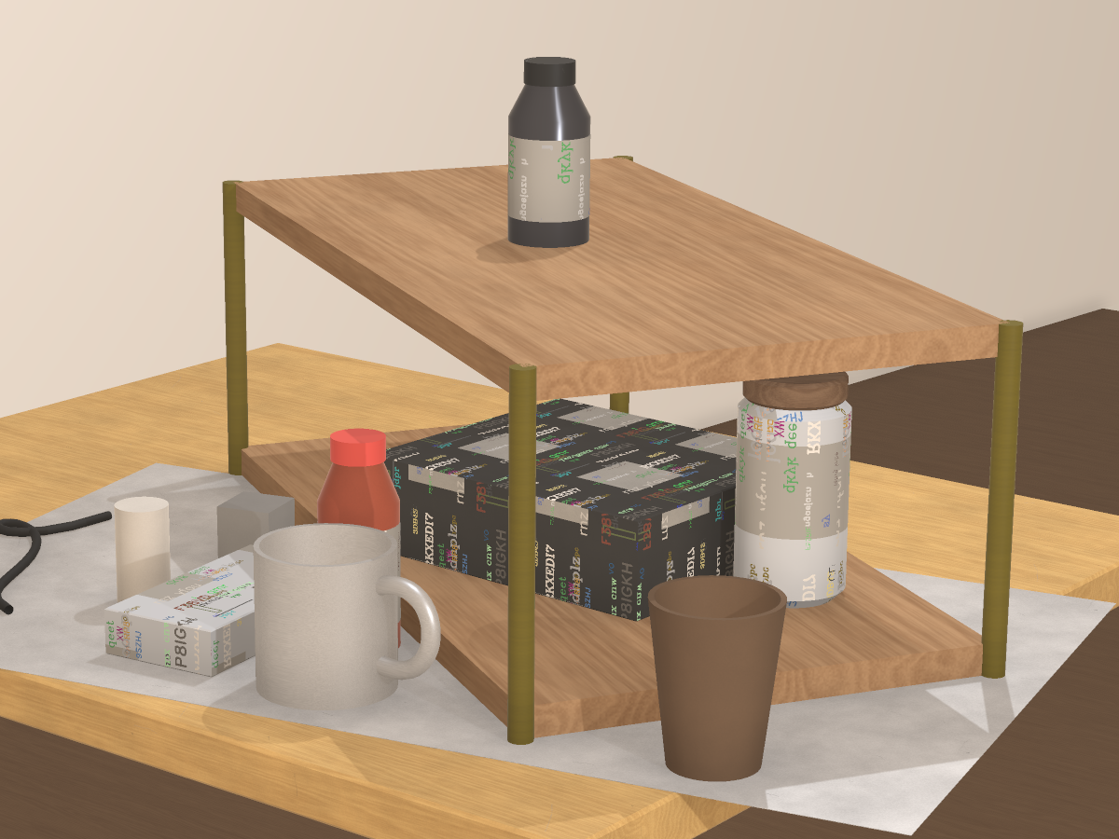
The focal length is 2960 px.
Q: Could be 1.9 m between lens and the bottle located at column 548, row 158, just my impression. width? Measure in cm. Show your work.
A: Distance ≈ 170.5 cm
Edge pixels: (508, 152), (589, 152)
Span in pixels = 589 - 508 = 81 px
Physical span = distance × span in pixels / focal length = 170.5 × 81 / 2960 = 4.7 cm
